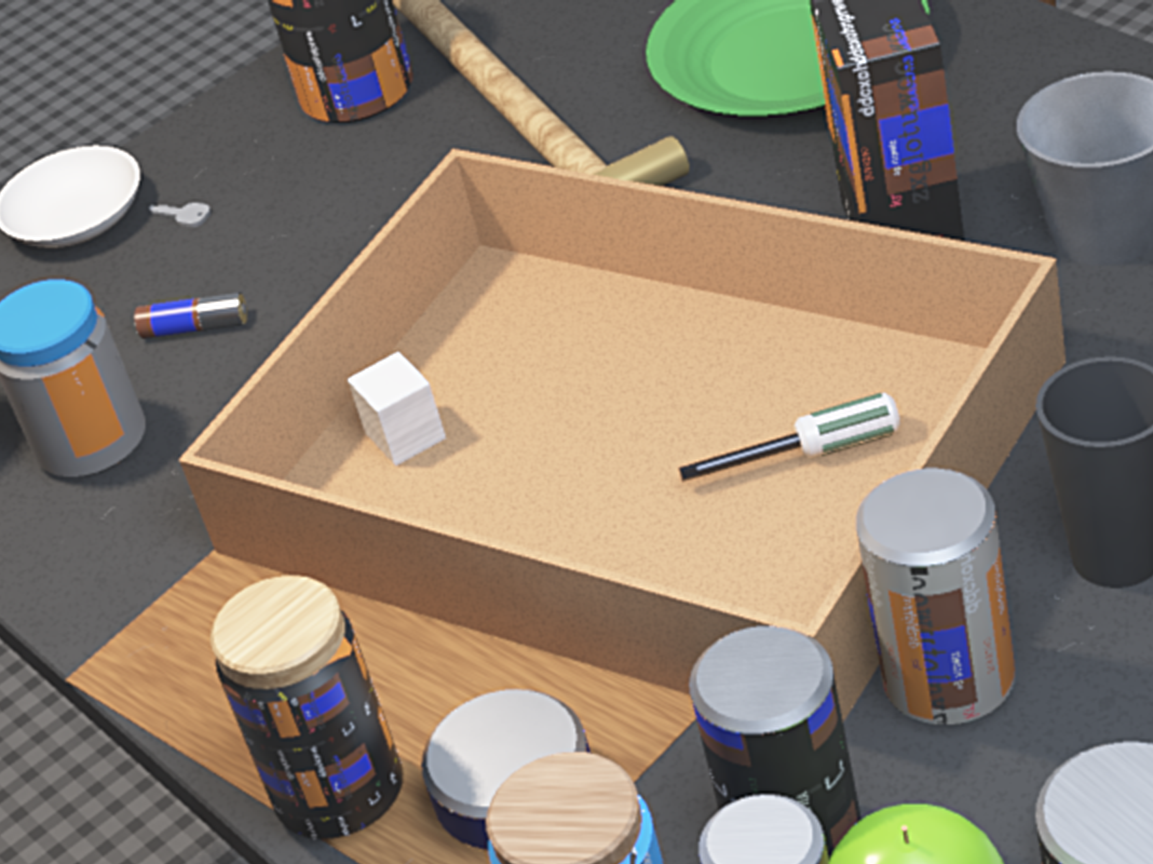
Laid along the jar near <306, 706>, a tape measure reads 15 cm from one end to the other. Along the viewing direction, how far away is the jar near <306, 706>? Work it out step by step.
Real size ~ 15.0 cm (given)
Edges: (257, 583), (357, 832)
Apparent size = sqrt((357 - 257)**2 + (832 - 583)**2) = 268 px
Focal length ~ 2620 px
Depth = focal length * real size / apparent size = 2620 * 15.0 / 268 = 146.6 cm
